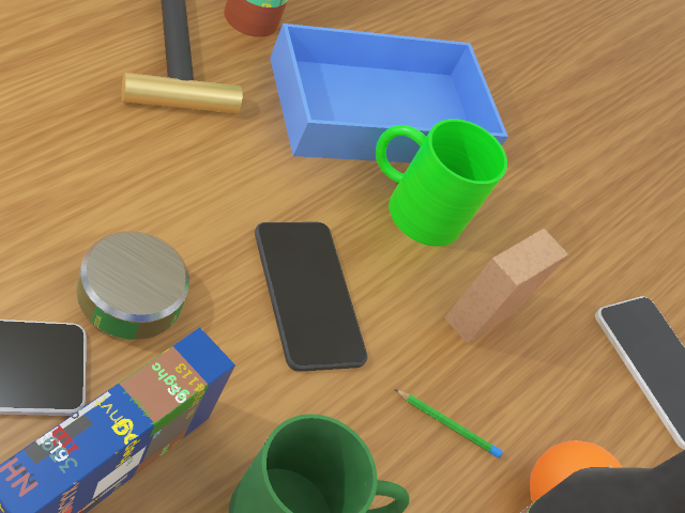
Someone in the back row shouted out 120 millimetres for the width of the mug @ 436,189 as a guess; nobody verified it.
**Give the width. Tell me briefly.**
I'd estimate 111 millimetres.

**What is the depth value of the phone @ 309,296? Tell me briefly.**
796 millimetres or so.

